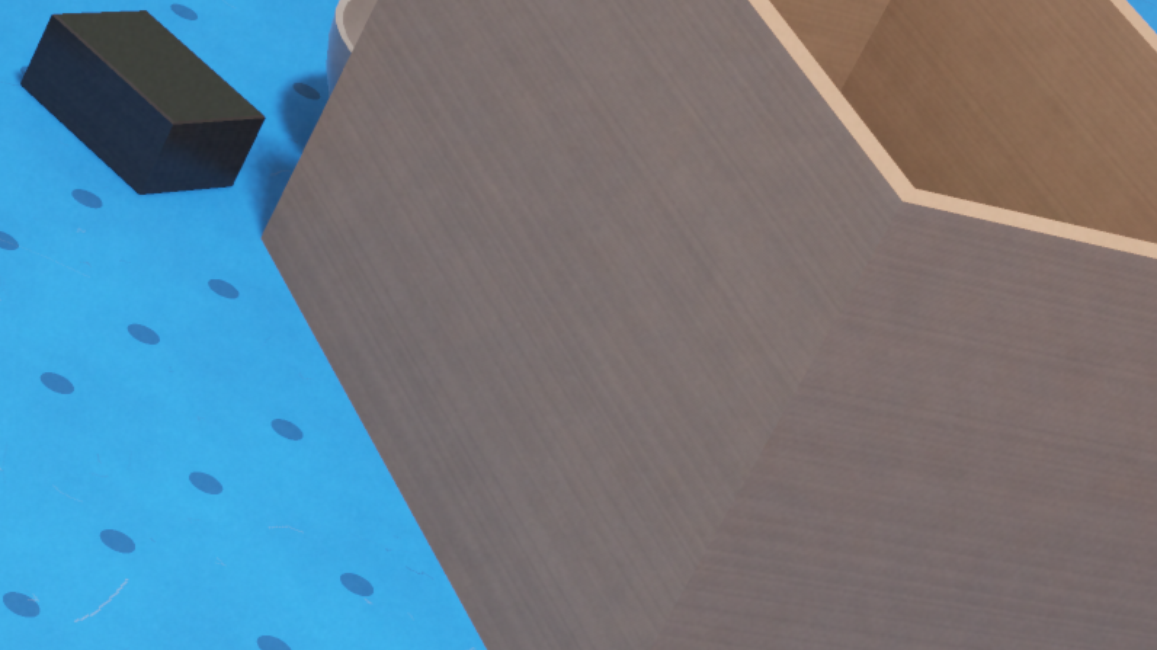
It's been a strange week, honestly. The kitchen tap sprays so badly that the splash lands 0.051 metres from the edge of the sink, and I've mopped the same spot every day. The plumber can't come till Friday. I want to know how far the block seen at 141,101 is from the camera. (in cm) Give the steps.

True span ~ 8.7 cm
Opposite edges: (49, 19), (233, 183)
Span in the image = sqrt((233 - 49)**2 + (183 - 19)**2) = 246 px
Focal length ~ 4040 px
Depth = focal length * true span / span in the image = 4040 * 8.7 / 246 = 142.9 cm
